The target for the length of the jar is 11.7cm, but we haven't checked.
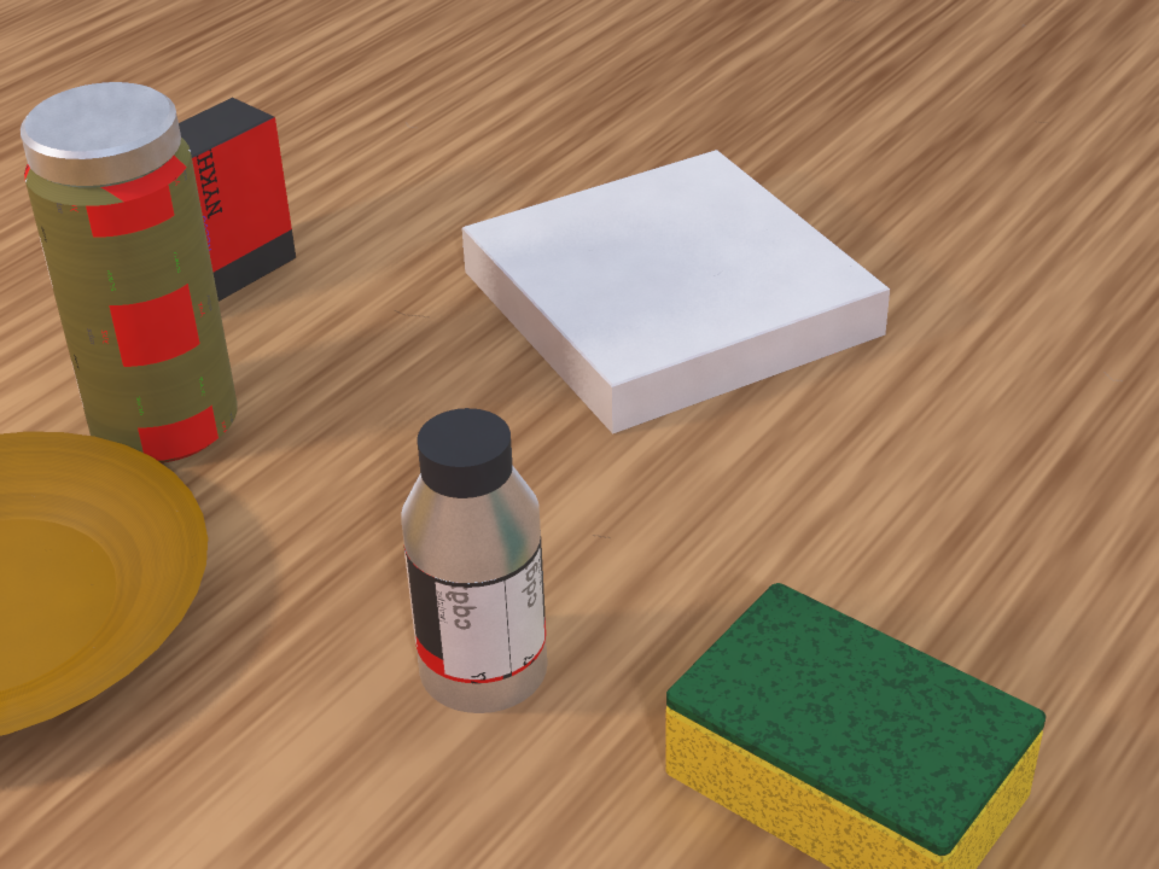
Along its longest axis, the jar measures 15.2cm.
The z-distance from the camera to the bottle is 56.5cm.
